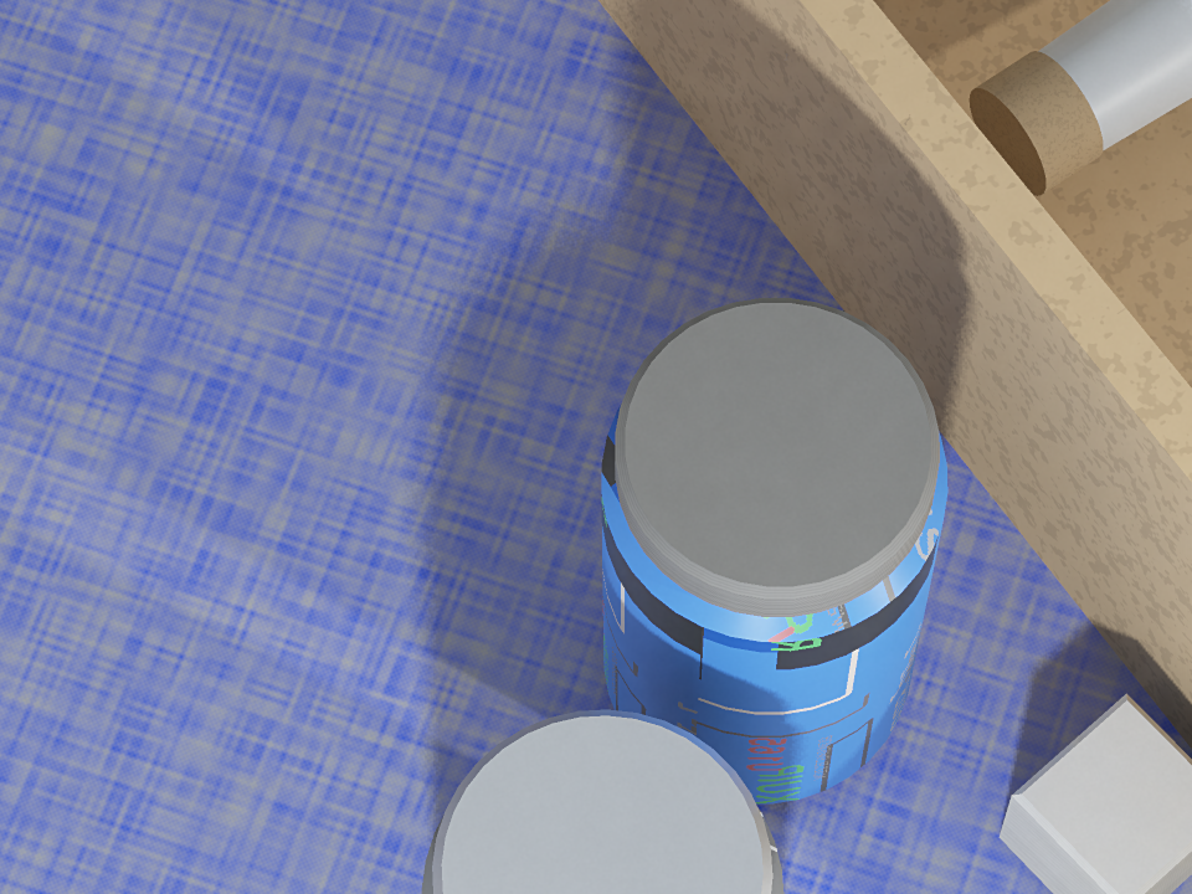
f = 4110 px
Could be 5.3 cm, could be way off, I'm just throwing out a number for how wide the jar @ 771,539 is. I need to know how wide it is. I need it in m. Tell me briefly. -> My estimate is 0.071 metres.
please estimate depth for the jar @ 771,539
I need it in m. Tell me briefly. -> Somewhere near 0.834 metres.
